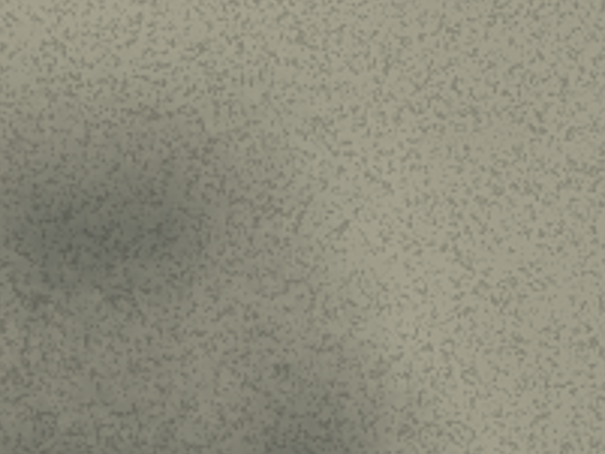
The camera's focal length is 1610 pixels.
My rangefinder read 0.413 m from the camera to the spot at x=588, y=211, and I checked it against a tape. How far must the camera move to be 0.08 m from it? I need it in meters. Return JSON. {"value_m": 0.333}
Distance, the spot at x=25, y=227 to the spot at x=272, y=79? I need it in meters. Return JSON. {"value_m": 0.07}
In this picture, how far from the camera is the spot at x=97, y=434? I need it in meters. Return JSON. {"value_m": 0.367}
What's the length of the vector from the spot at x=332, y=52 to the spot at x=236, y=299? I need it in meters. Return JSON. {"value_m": 0.065}
